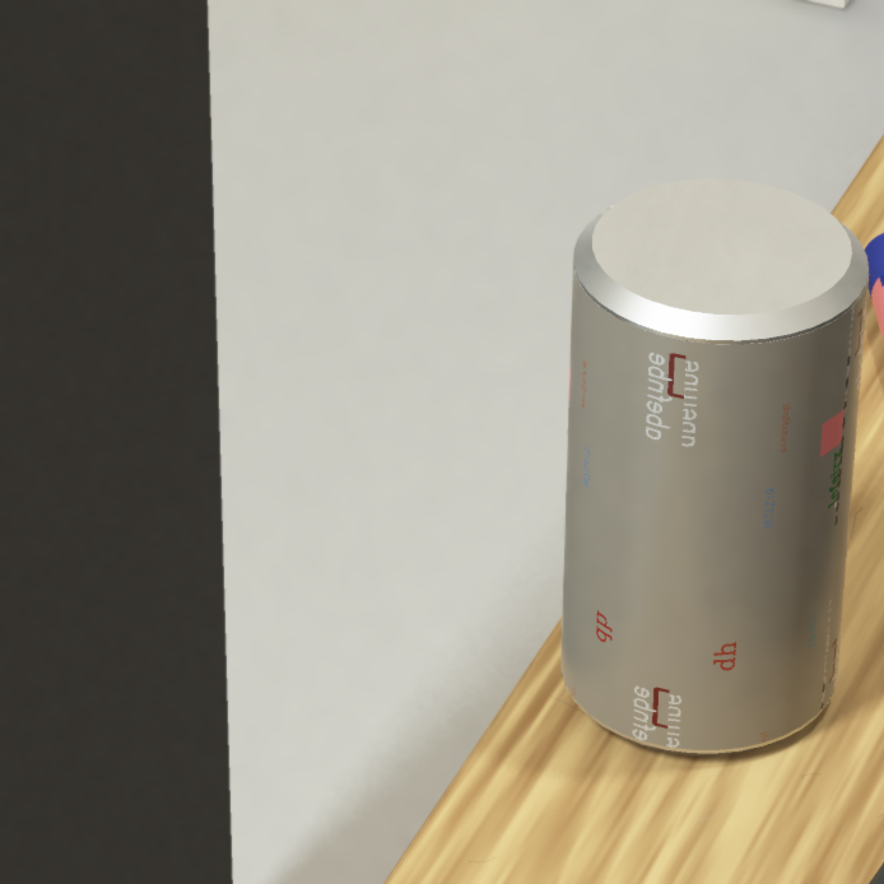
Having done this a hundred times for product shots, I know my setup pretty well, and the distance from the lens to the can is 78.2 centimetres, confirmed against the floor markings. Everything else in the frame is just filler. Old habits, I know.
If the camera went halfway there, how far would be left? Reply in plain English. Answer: Going by the figure you gave, it's 39.1 centimetres.
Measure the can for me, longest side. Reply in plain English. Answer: 11.6 centimetres end to end.
